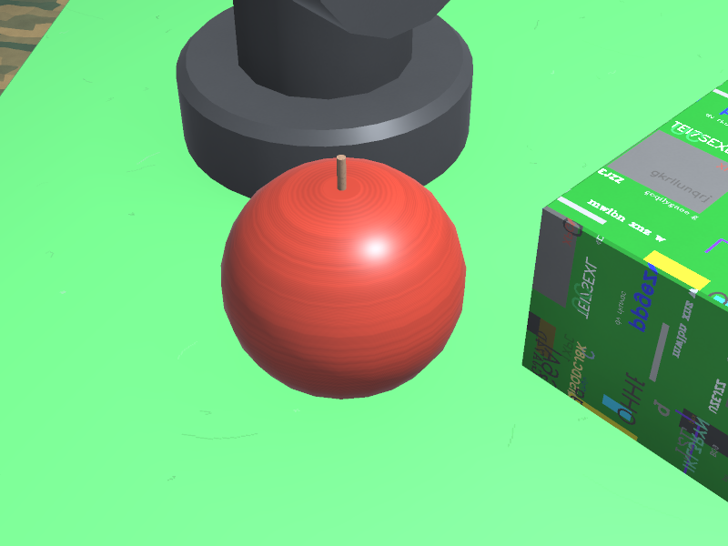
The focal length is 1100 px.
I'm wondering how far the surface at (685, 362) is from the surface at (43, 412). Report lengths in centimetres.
18cm.

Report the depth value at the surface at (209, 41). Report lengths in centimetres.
42cm.

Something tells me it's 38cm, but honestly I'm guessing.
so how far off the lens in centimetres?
42cm.

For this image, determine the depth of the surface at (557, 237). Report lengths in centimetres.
30cm.

